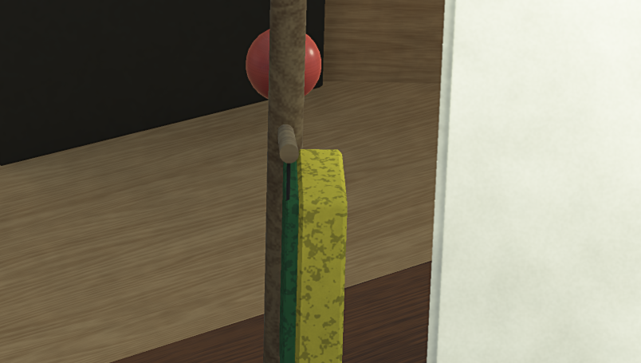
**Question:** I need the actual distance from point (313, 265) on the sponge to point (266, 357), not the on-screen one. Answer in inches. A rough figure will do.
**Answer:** 8 inches

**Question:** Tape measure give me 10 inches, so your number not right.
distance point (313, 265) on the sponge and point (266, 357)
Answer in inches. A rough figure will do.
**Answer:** 10 inches

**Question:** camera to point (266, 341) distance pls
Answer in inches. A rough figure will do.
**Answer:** 59 inches

